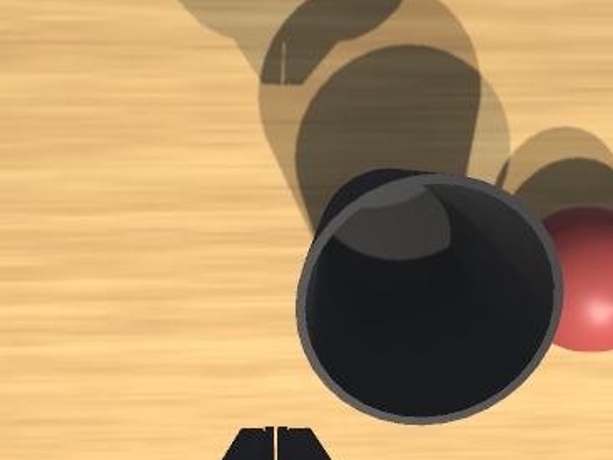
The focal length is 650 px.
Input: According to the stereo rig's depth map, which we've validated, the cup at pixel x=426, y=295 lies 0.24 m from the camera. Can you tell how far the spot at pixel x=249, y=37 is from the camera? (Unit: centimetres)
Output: 22.2
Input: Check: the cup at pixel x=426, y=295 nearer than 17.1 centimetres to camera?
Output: no
